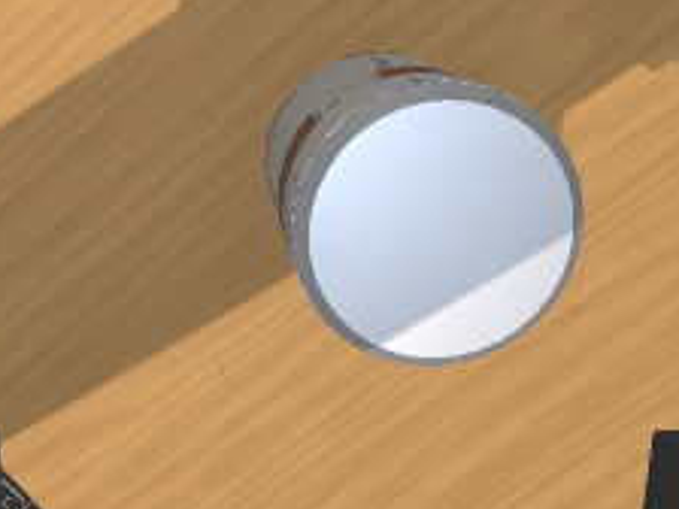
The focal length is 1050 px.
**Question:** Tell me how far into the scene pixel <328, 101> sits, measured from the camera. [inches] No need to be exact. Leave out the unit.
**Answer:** 12

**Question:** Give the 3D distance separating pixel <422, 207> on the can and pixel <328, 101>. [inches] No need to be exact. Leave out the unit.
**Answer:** 2

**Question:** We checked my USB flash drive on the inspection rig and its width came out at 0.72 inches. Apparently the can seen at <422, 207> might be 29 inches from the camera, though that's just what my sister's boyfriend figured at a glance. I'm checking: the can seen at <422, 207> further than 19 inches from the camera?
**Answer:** no

